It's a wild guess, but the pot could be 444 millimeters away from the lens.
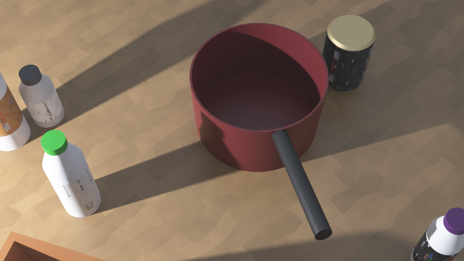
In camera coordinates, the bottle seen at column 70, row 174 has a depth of 751 millimeters.
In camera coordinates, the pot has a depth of 958 millimeters.
